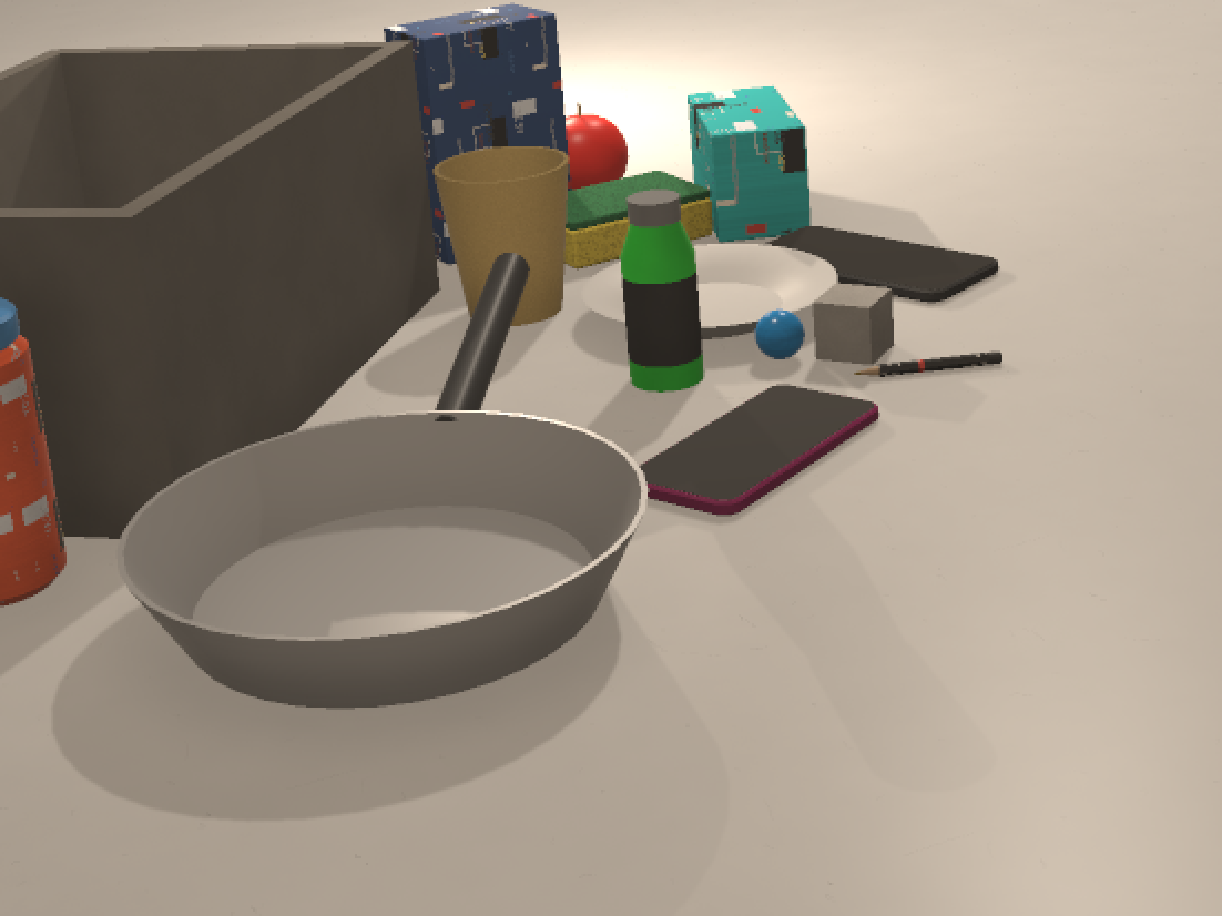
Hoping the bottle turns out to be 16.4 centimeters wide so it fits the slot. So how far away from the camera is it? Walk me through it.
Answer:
Physical size ≈ 4.1 cm
Opposite edges: (625, 294), (698, 288)
Apparent size = √((698 − 625)² + (294 − 288)²) = 73 px
Focal length ≈ 2060 px
Depth = focal length × physical size / apparent size = 2060 × 4.1 / 73 = 115.7 cm
